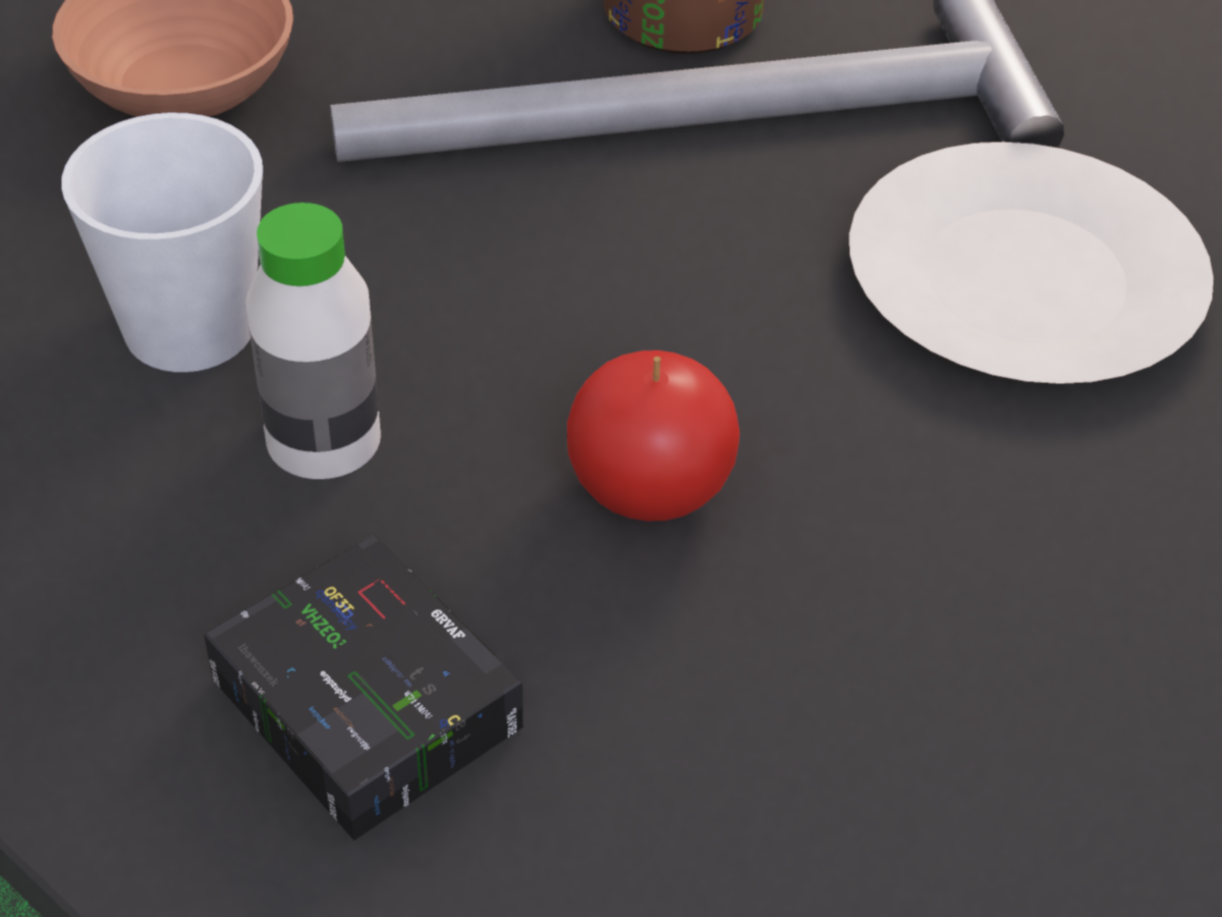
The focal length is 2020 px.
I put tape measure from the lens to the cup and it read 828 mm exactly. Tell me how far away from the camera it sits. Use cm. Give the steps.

Depth = 82.8 cm, as given
Answer: 82.8 cm
